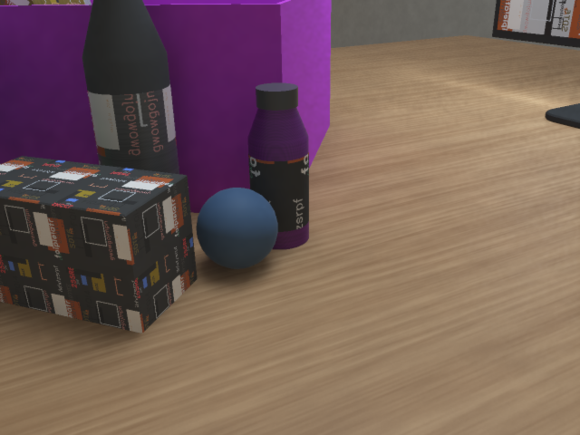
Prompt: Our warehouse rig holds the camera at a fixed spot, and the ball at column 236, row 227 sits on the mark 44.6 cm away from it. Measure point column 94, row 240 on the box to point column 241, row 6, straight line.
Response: approx. 25 cm

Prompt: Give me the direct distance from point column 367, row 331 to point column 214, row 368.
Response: approx. 11 cm

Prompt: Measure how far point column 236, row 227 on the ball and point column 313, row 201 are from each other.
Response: approx. 18.6 cm

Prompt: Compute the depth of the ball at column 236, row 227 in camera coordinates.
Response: 44.6 cm

